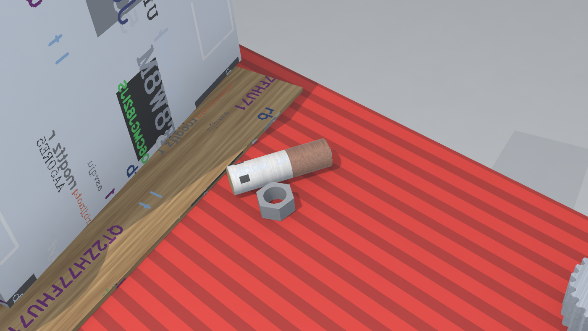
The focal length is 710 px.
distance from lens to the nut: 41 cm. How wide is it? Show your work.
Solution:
Distance from the camera = 41.0 cm (your figure)
Endpoints: (258, 206), (293, 196)
Apparent size = √((293 - 258)² + (206 - 196)²) = 36 px
True size = distance from the camera · apparent size / focal length = 41.0 · 36 / 710 = 2.1 cm
